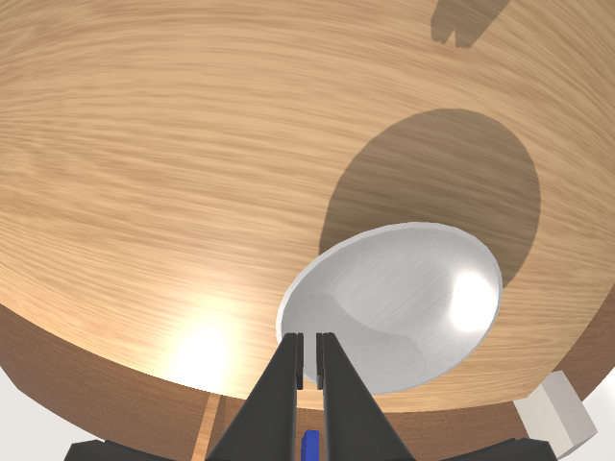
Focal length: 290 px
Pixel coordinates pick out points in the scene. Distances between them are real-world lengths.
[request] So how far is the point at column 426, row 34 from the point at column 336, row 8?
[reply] They're about 1.9 inches apart.
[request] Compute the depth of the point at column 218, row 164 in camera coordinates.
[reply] Estimated at 5.8 inches.
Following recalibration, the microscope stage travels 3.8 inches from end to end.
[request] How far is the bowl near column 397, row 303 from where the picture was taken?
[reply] It's roughly 7.1 inches from the lens.
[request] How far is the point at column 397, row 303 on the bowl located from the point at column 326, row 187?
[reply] The distance is about 3.6 inches.
